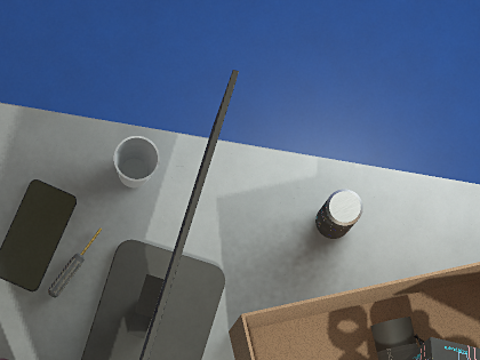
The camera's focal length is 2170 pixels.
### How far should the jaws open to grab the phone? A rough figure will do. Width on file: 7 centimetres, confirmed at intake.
7 centimetres

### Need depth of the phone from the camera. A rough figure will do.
It's 309 centimetres away.

